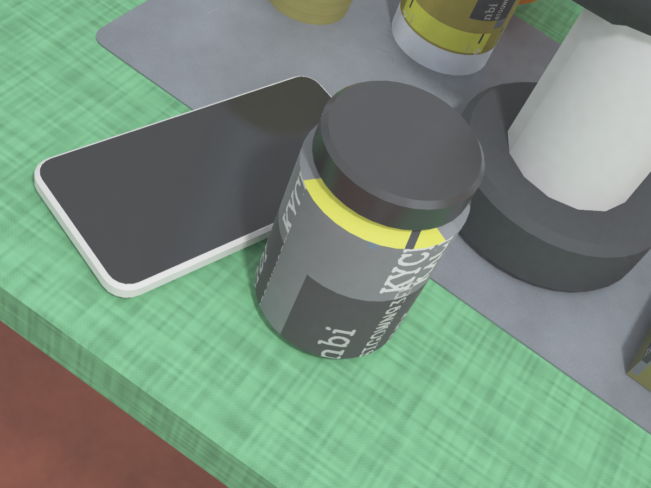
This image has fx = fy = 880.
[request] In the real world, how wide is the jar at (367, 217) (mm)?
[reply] 61 millimeters
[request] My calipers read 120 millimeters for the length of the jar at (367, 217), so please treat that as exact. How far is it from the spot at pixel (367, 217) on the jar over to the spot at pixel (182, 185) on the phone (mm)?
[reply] 128 millimeters
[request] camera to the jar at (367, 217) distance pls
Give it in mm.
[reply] 314 millimeters
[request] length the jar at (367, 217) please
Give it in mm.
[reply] 120 millimeters
